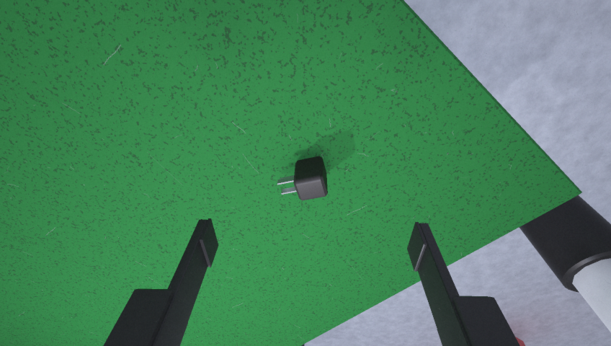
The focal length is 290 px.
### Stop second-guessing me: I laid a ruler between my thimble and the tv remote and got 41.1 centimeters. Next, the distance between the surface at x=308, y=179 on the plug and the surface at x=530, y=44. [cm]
128.3 centimeters

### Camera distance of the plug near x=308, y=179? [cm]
25.9 centimeters

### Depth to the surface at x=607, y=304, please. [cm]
32 centimeters

